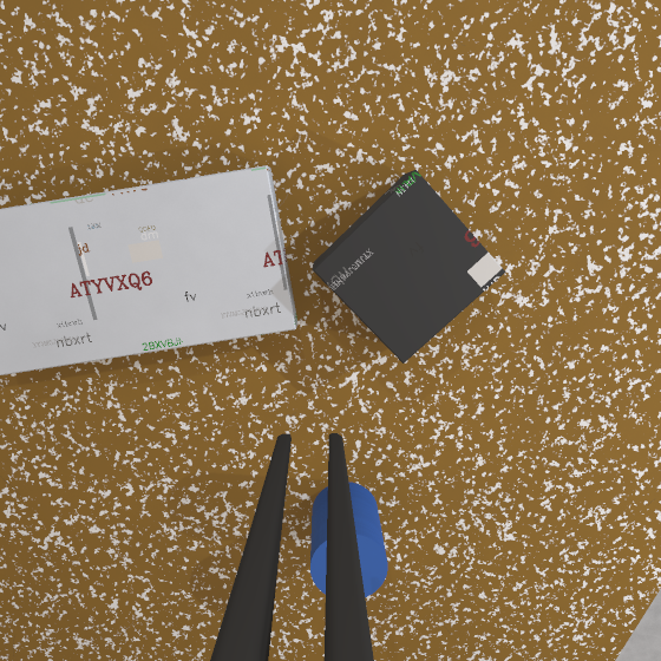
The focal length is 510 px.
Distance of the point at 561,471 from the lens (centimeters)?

35.8

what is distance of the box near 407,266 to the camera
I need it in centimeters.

28.1

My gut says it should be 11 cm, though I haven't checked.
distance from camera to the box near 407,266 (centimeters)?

28.1

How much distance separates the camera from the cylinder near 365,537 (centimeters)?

30.1

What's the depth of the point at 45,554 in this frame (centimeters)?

36.7

